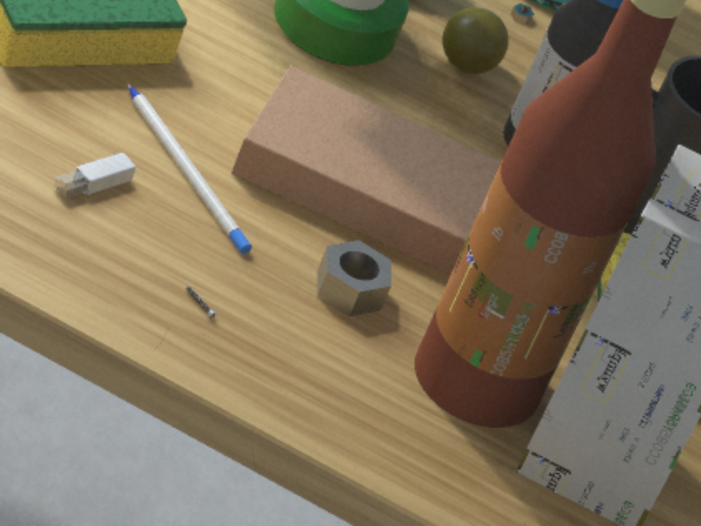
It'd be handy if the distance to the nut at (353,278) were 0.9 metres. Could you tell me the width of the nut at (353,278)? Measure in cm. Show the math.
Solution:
Distance ≈ 174.7 cm
Edge pixels: (319, 263), (387, 292)
Size in the image = √((387 - 319)² + (292 - 263)²) = 74 px
Focal length ≈ 3050 px
Actual size = distance × size in the image / focal length = 174.7 × 74 / 3050 = 4.2 cm
